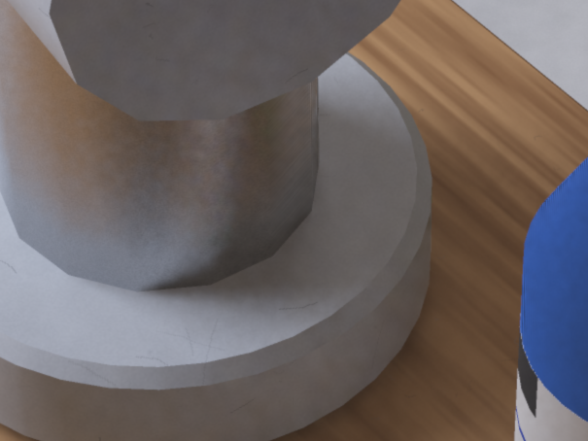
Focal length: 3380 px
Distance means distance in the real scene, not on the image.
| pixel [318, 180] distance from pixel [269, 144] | 50 millimetres |
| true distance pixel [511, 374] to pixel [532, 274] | 175 millimetres |
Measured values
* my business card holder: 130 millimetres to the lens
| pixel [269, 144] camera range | 837 millimetres |
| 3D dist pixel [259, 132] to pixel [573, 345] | 157 millimetres |
